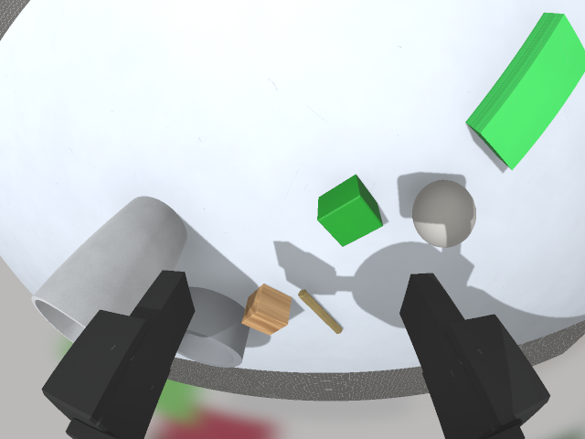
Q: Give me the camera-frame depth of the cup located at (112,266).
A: around 12.1 centimetres
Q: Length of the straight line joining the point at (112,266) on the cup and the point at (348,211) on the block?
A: around 13.5 centimetres
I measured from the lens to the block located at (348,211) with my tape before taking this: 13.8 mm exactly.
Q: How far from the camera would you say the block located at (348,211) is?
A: I think there's been a mix-up: it looks like 13.8 centimetres, not 13.8 mm.
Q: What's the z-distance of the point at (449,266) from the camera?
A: around 19 centimetres
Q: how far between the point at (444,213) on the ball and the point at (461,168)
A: around 4.3 centimetres
